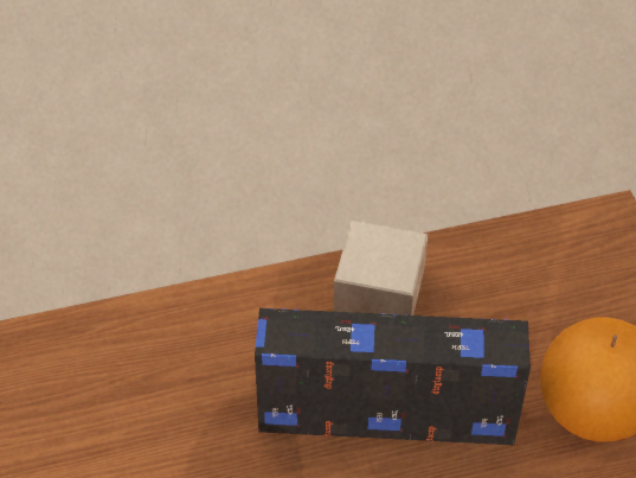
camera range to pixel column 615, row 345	34.8 inches
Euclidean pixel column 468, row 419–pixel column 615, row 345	4.1 inches
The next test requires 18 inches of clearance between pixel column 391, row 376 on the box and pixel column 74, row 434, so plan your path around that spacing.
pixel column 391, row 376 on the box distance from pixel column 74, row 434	8.6 inches
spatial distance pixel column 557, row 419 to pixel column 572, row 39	54.2 inches
